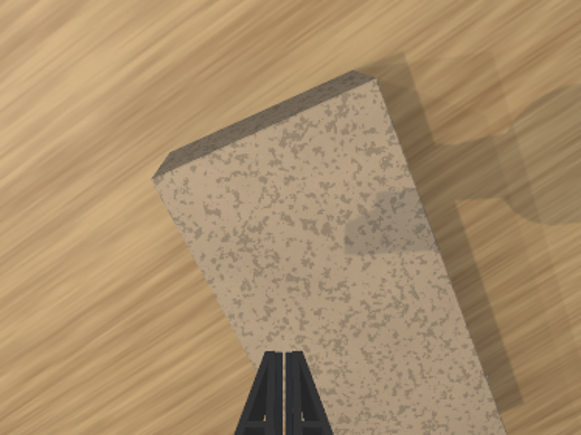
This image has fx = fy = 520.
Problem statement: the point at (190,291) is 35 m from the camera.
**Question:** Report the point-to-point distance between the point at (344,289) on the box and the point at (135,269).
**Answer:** 0.12 m

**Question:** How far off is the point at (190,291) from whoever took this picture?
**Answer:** Roughly 0.3 m. The 35 m figure must have the wrong number or unit.

